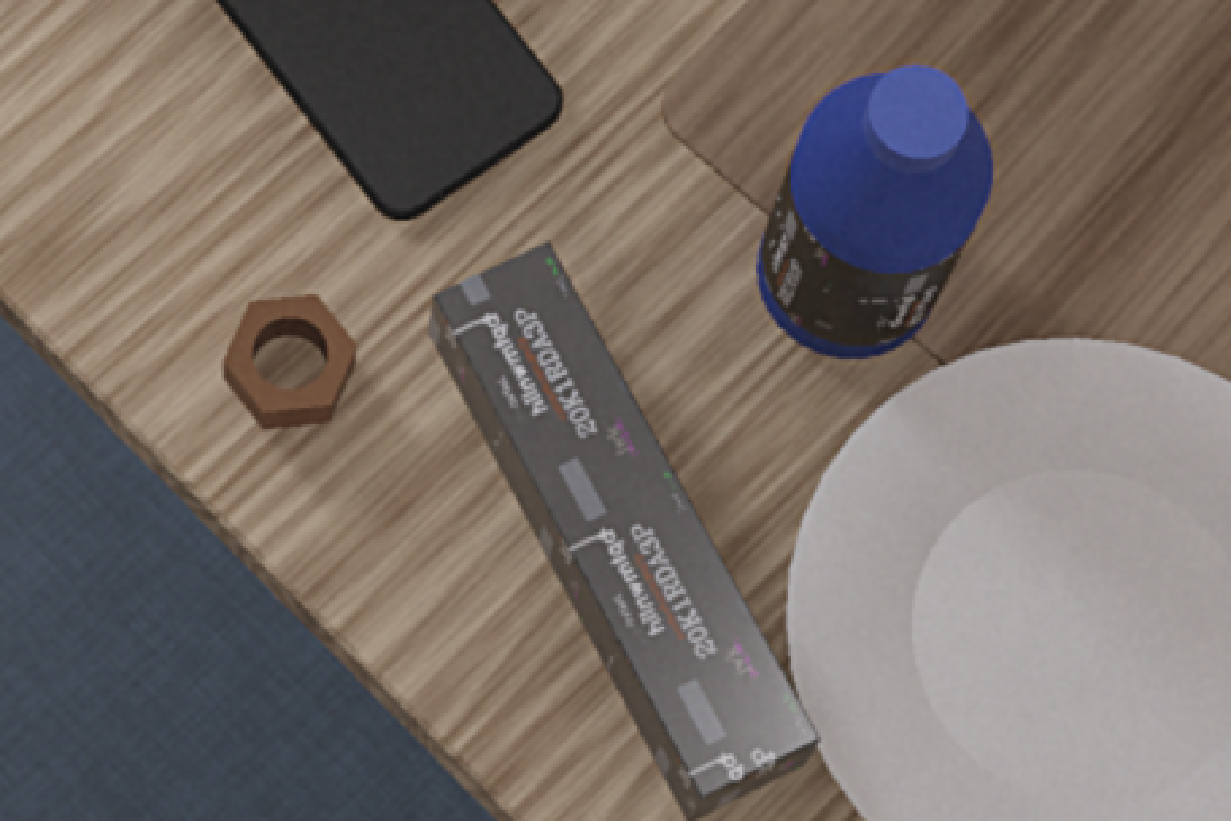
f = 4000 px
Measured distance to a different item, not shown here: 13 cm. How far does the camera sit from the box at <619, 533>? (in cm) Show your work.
Physical span ≈ 4.9 cm
Opposite edges: (551, 566), (684, 495)
Apparent span = √((684 - 551)² + (566 - 495)²) = 151 px
Depth = focal length × physical span / apparent span = 4000 × 4.9 / 151 = 129.8 cm
